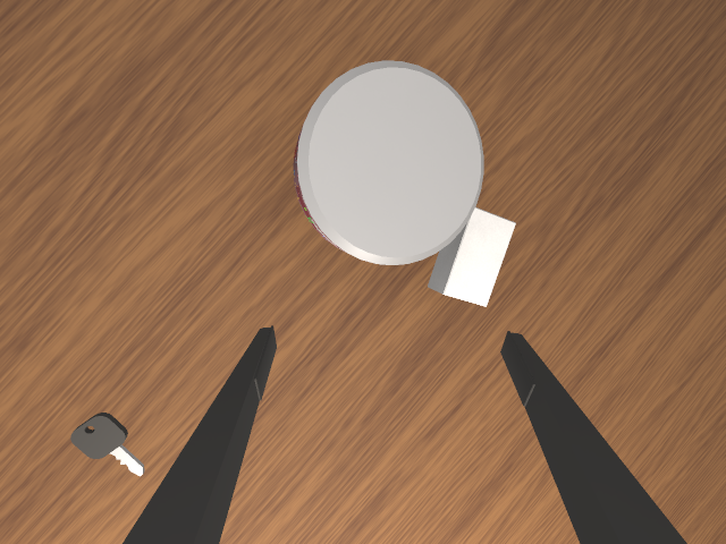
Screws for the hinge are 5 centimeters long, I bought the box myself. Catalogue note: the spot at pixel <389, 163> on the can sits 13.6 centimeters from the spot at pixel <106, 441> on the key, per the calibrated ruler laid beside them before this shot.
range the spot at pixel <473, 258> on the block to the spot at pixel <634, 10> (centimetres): 13.1
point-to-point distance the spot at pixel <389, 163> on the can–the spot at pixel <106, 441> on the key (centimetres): 13.6
